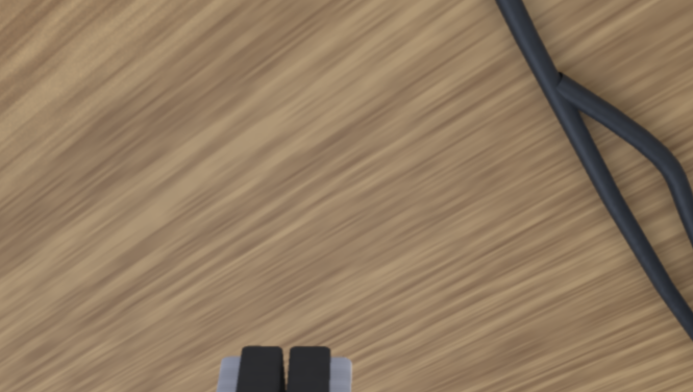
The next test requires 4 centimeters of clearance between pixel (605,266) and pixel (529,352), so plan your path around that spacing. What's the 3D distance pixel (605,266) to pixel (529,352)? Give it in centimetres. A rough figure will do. 5 centimeters
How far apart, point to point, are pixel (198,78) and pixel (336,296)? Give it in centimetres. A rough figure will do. 9 centimeters
